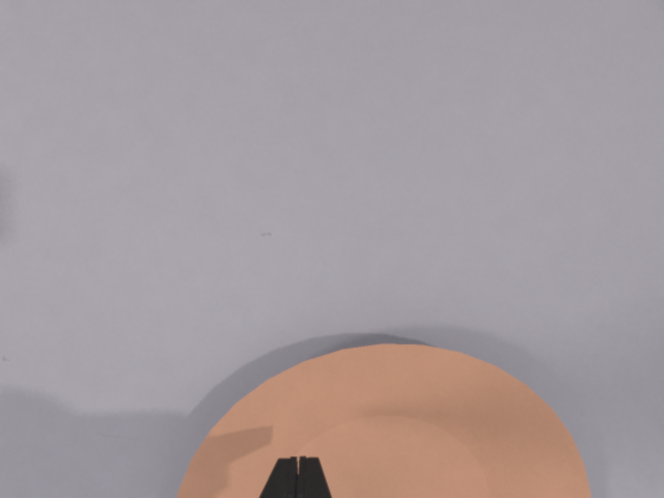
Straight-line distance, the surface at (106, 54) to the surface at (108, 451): 152 millimeters.
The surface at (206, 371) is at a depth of 179 millimeters.
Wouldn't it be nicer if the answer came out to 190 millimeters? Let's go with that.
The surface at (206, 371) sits 179 millimeters from the camera.
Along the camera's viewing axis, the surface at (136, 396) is 180 millimeters out.
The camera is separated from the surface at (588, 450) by 195 millimeters.
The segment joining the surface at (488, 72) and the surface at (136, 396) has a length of 181 millimeters.
